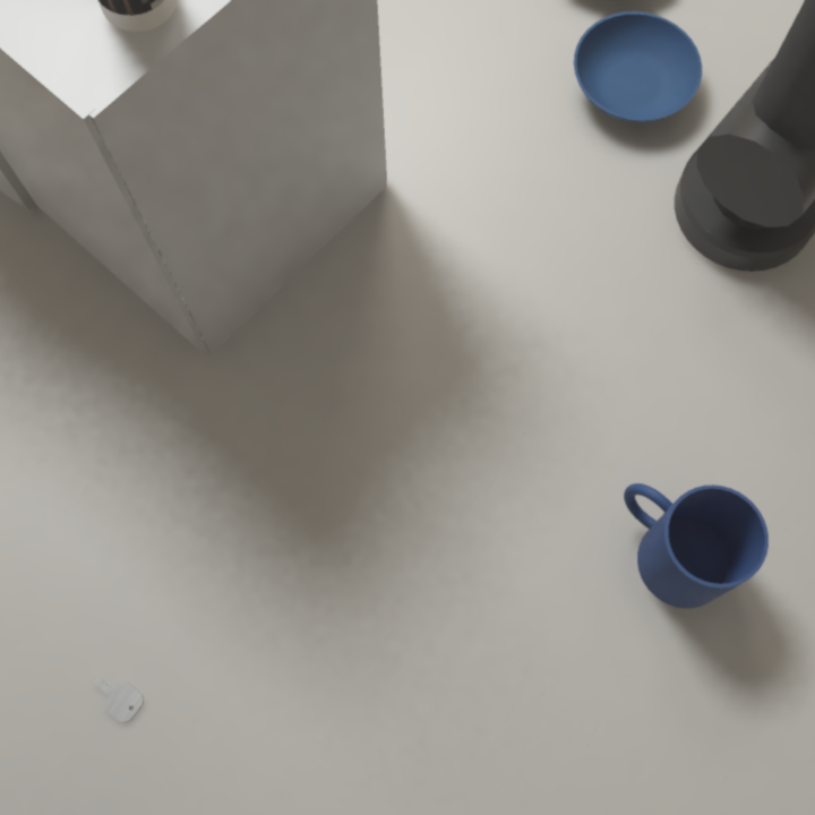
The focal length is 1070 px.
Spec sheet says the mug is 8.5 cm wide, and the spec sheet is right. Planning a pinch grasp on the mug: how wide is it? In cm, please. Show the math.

Real size ≈ 8.5 cm, as given
So the width is 8.5 cm.
